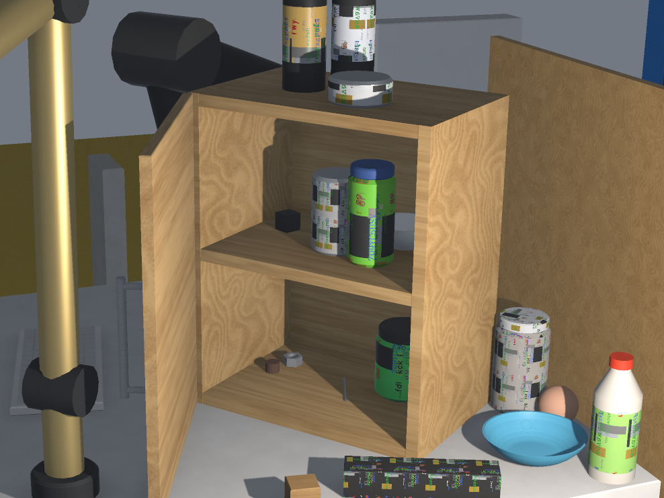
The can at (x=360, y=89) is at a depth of 5.5 feet.
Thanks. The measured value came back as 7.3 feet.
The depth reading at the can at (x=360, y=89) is 7.3 feet.
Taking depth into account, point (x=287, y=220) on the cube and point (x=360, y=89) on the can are 1.3 feet apart.
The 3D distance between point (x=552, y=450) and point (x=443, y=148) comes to 2 feet.
